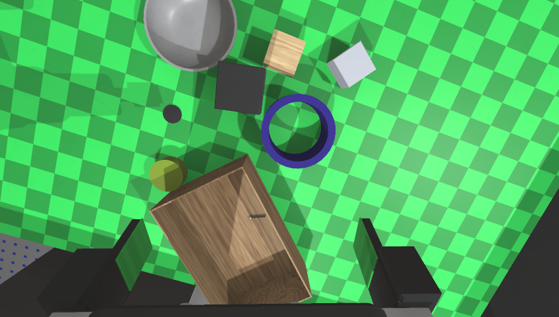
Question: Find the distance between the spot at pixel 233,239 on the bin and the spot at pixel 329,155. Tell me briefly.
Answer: Approximately 20.1 centimetres.

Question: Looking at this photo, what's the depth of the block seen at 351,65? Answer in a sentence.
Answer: It's roughly 31.9 centimetres from the lens.

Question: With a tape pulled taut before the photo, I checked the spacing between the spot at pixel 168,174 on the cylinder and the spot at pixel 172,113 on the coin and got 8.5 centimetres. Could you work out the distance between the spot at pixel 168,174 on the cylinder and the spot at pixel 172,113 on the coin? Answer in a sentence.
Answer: It's 8.5 centimetres, as stated.

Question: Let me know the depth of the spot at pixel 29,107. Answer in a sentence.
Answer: The depth is 35.9 centimetres.

